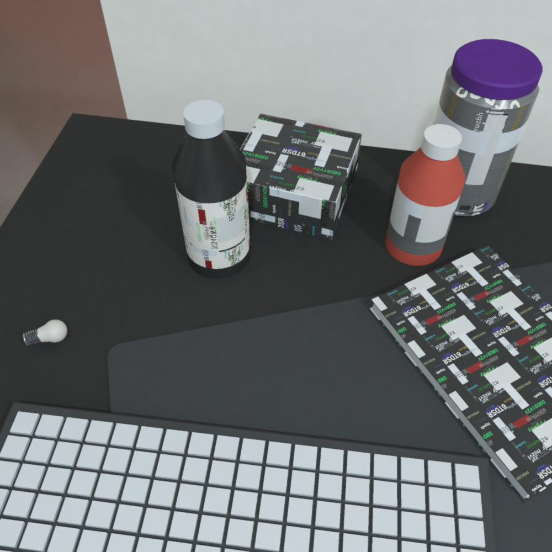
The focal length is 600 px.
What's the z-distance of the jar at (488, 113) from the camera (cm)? 50.3
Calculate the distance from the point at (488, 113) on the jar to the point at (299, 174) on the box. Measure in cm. 17.4
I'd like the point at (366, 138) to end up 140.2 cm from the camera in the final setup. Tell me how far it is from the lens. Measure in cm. 86.2
